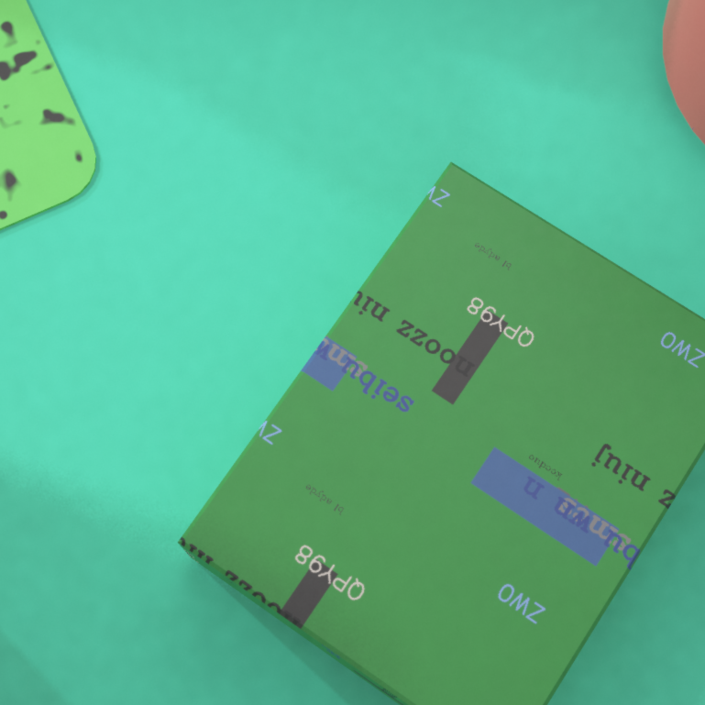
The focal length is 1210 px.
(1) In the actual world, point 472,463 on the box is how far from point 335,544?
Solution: Roughly 3 centimeters
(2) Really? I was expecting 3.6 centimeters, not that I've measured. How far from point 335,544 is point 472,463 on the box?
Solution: Roughly 3 centimeters
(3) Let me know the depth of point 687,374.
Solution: Roughly 23.2 centimeters
